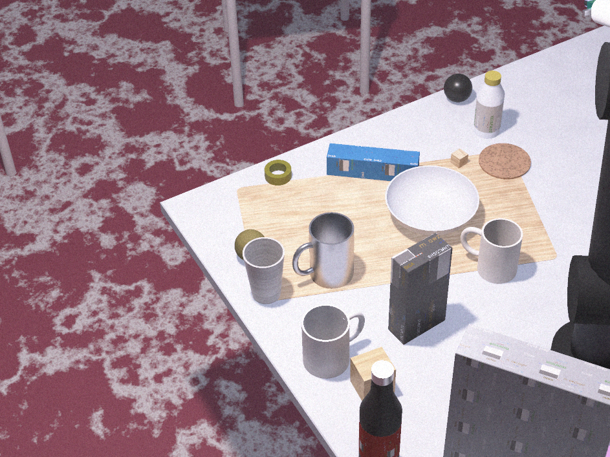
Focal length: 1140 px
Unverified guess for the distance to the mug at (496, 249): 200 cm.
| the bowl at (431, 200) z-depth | 208 cm |
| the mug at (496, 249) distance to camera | 188 cm |
